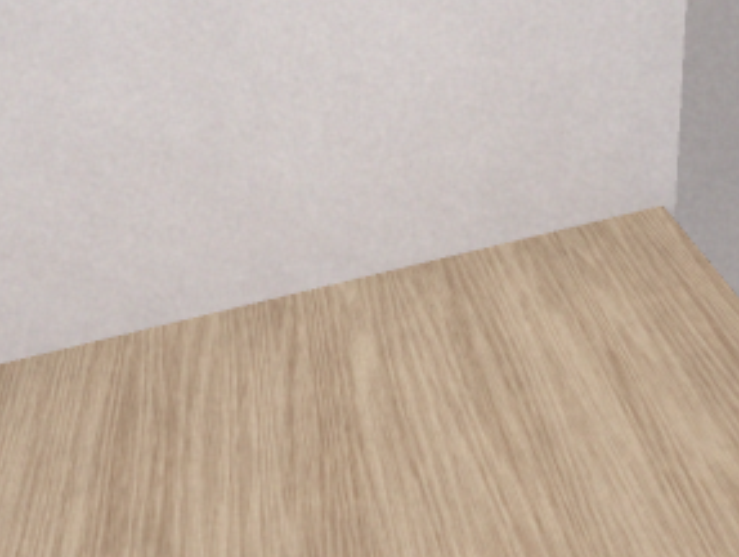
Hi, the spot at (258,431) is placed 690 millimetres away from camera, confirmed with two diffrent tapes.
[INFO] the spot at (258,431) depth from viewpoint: 690 millimetres
